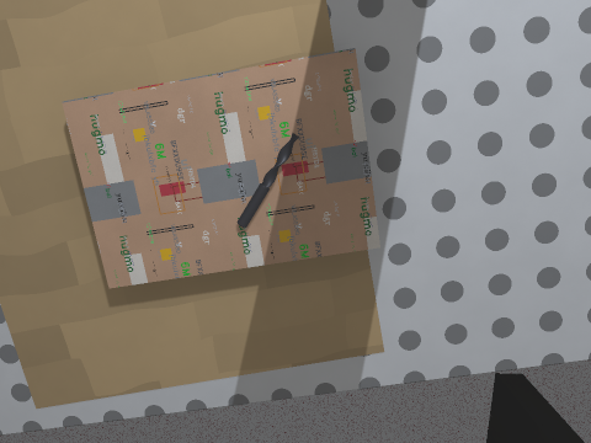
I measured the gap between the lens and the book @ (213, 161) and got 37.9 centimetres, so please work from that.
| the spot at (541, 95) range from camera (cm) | 39.6 |
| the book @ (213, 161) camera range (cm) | 37.9 |
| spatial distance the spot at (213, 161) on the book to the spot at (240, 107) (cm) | 4.3 |
